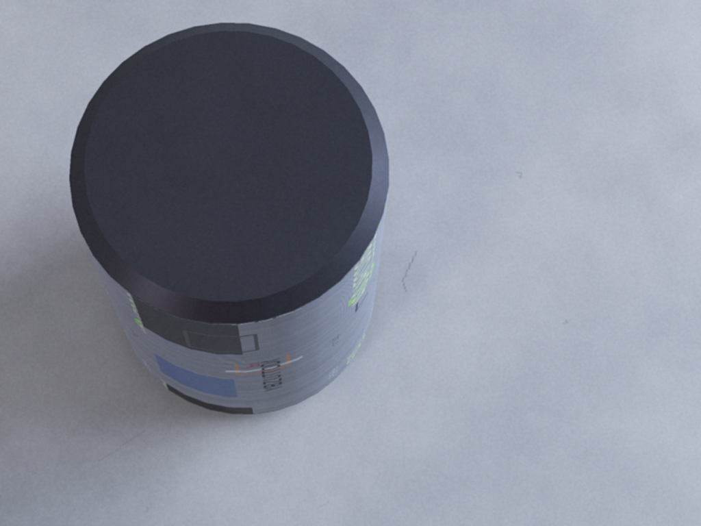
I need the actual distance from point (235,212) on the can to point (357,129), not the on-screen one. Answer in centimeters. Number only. 3.4
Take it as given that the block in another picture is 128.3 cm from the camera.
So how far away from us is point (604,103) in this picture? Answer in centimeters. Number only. 50.5
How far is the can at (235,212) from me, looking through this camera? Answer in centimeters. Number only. 37.6
